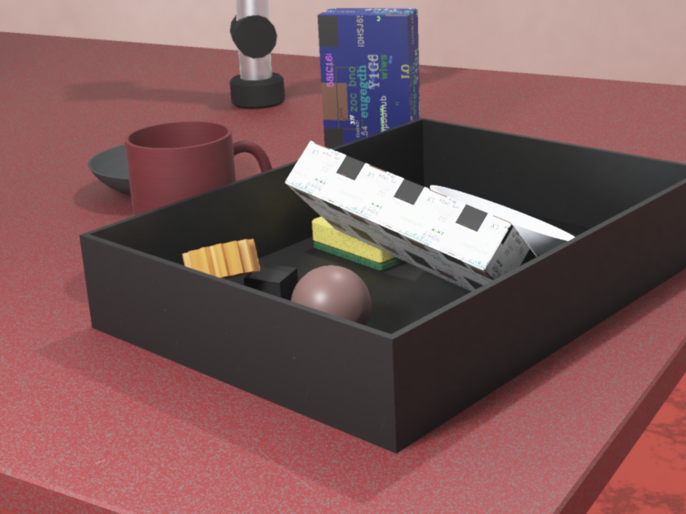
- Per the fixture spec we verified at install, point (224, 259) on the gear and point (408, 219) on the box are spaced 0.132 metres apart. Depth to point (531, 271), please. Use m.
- About 0.746 metres
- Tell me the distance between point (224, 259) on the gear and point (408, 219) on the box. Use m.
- 0.132 metres
